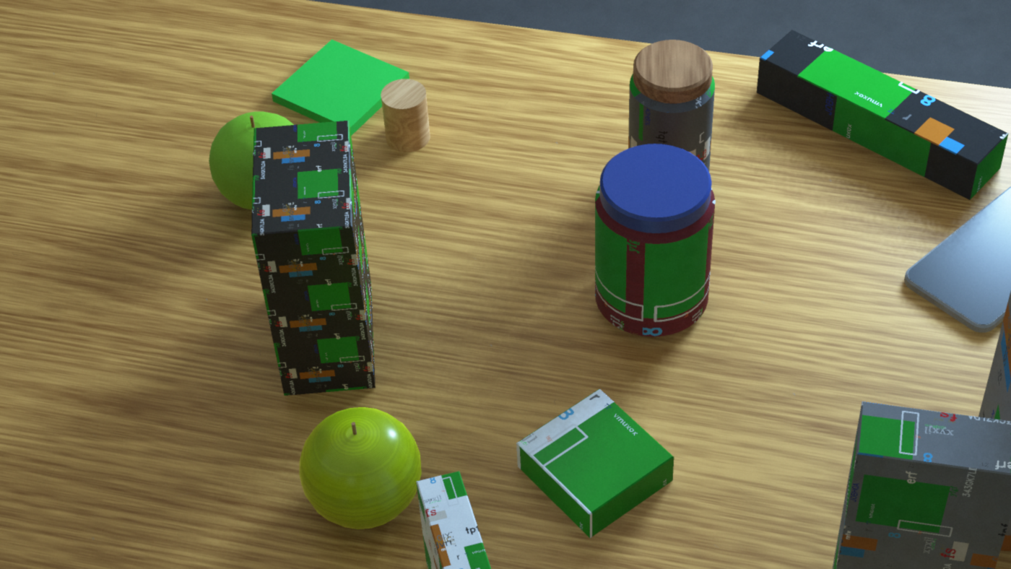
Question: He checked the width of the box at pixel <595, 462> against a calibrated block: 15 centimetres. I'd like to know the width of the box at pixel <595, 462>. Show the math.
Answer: Real size = 15.0 cm (your figure)
No estimate is needed, so the answer is 15.0 cm.
